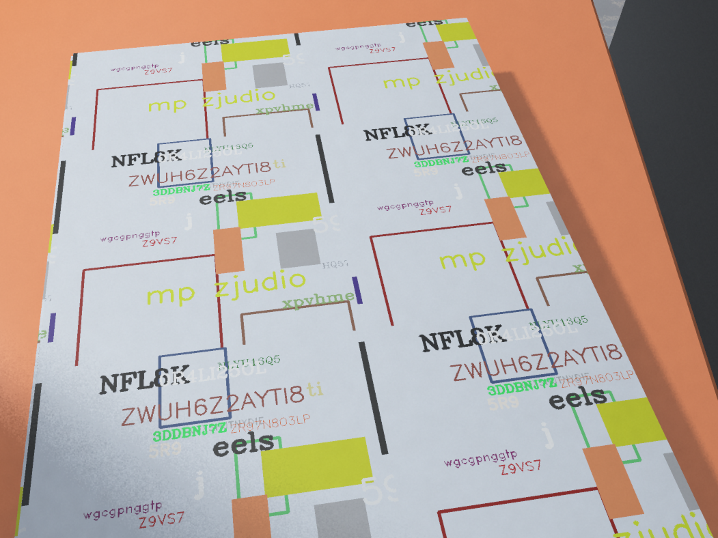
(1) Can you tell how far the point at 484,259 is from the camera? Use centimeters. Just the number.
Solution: 19.4
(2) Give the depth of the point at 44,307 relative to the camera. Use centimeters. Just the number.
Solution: 18.1
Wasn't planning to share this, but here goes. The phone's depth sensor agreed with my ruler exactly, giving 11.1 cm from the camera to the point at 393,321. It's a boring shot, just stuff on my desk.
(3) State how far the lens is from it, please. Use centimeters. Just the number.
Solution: 11.1
